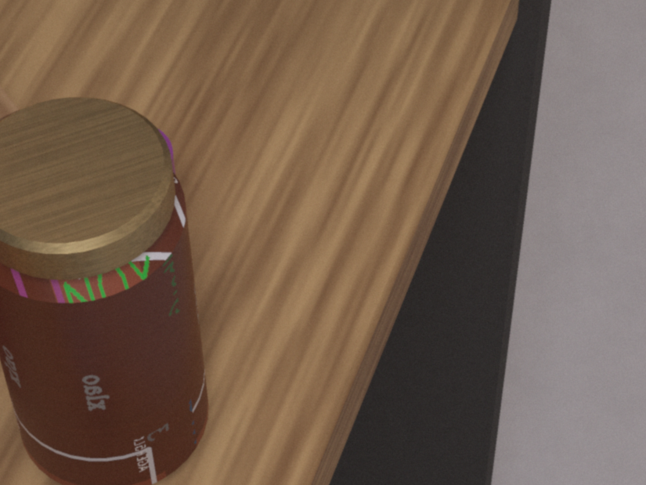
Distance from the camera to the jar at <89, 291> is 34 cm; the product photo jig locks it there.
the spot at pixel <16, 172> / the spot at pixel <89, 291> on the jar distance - 3 cm
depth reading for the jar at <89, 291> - 34 cm
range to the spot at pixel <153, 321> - 36 cm
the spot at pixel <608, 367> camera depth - 103 cm
